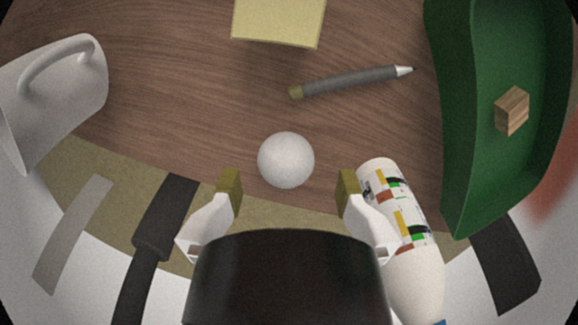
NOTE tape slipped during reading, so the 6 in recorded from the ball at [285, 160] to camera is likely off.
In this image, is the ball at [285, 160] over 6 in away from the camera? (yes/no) no
